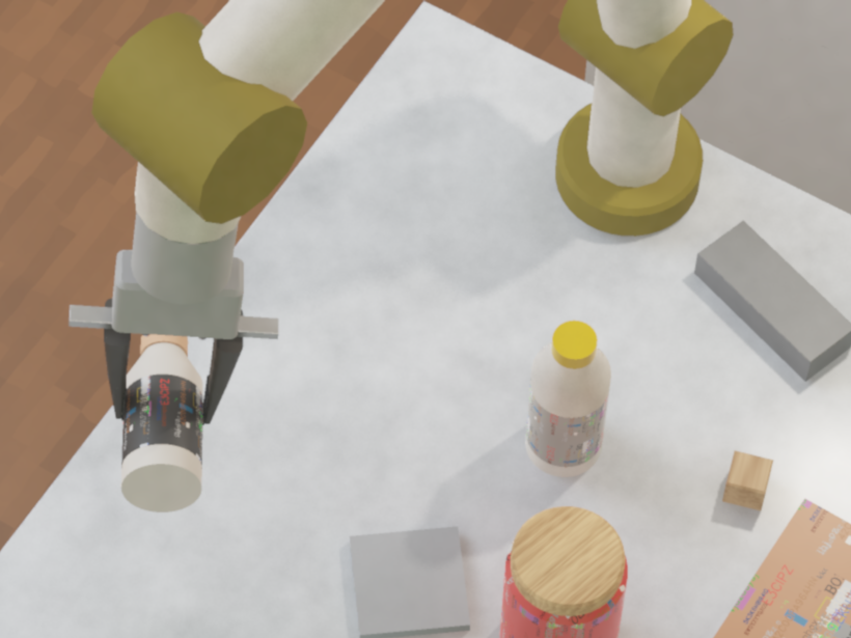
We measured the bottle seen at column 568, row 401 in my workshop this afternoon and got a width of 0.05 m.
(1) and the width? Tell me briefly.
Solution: 0.05 m wide.
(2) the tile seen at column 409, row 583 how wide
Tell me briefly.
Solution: 0.07 m wide.
